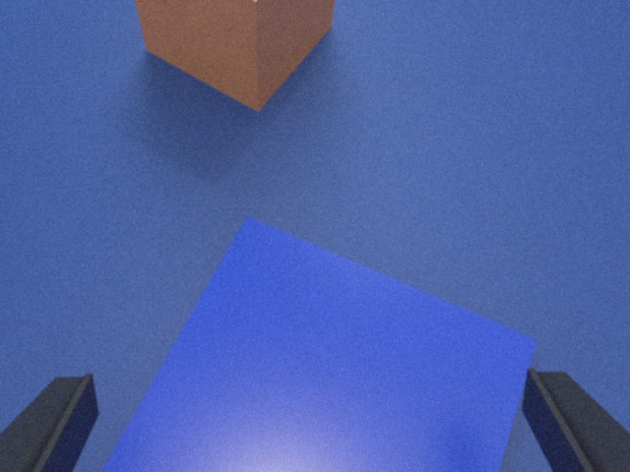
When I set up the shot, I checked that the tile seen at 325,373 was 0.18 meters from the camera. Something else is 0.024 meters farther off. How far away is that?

0.204 meters

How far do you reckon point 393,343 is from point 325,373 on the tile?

0.022 meters

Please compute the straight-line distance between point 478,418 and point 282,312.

0.063 meters

